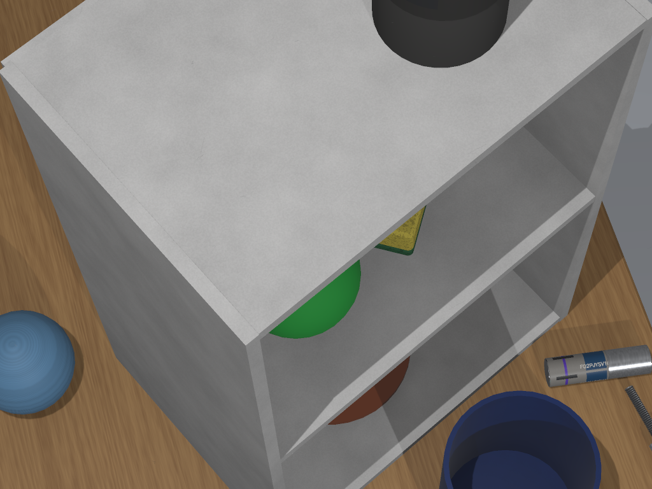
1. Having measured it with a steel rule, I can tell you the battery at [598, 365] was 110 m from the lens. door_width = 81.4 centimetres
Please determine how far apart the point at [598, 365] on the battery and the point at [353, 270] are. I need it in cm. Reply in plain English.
27 centimetres or so.
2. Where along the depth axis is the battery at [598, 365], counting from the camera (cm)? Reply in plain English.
Roughly 106.4 centimetres. The 110 m figure must have the wrong number or unit.
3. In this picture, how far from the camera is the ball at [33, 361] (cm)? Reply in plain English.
It's roughly 102.9 centimetres from the lens.
